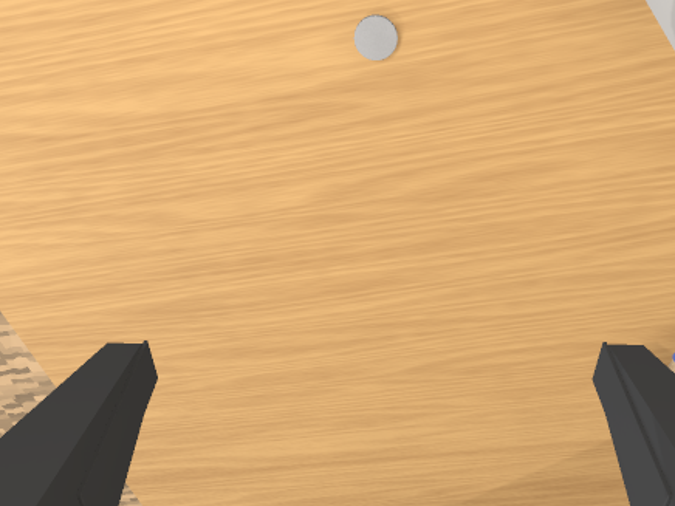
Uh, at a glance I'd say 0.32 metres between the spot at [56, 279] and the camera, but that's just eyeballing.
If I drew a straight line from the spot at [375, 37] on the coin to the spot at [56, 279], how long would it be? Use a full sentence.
The spot at [375, 37] on the coin and the spot at [56, 279] are 0.22 metres apart.
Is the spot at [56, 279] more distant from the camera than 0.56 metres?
No
